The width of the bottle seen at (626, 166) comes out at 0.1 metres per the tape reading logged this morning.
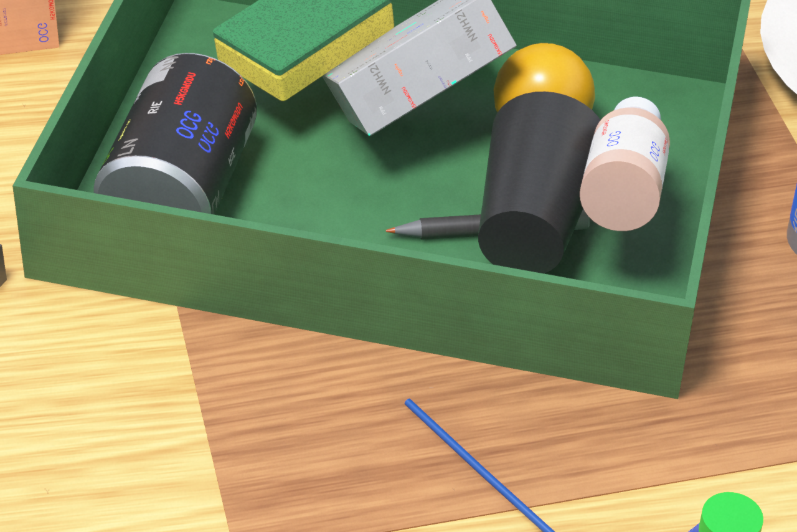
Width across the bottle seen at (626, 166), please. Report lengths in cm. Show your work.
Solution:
Actual size = 10.0 cm (as stated)
So the width is 10.0 cm.
